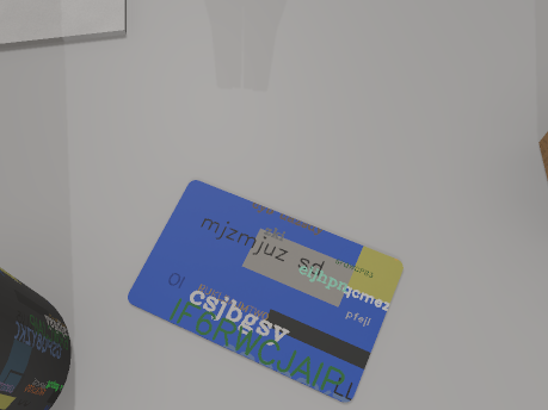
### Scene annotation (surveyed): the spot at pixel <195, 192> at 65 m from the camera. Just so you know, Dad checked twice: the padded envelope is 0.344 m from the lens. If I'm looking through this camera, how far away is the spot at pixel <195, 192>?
That 65 m doesn't fit this picture. I'd estimate 0.222 m.

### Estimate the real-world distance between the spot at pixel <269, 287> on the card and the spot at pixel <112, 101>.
around 0.104 m

